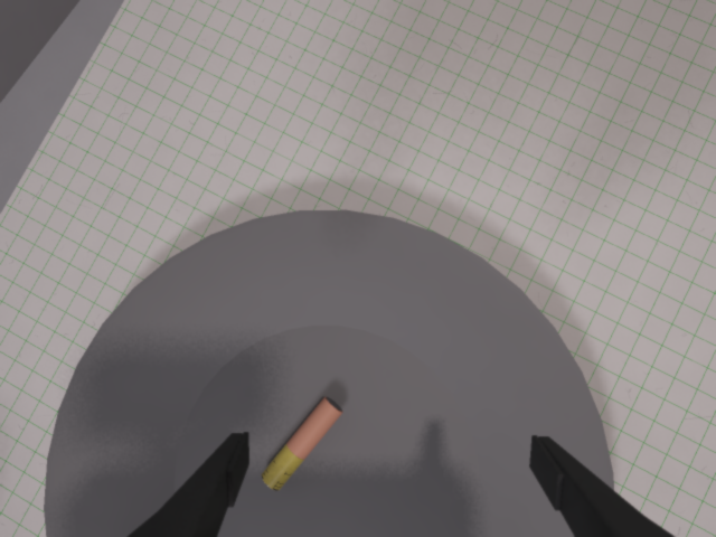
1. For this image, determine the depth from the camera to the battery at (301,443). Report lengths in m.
0.216
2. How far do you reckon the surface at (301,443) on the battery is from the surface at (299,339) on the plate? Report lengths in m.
0.045
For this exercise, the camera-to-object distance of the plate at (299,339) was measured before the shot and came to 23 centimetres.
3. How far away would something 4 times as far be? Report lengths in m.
0.92
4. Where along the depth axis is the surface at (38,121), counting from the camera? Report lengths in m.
0.257
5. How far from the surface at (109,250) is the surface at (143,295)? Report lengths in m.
0.041
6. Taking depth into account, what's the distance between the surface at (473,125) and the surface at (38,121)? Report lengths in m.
0.22
